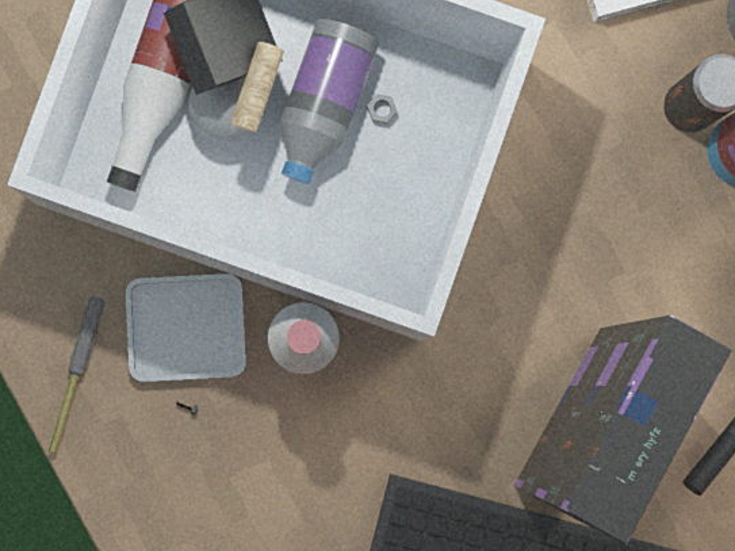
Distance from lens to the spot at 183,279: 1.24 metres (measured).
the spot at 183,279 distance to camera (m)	1.24
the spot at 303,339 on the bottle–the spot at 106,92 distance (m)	0.27
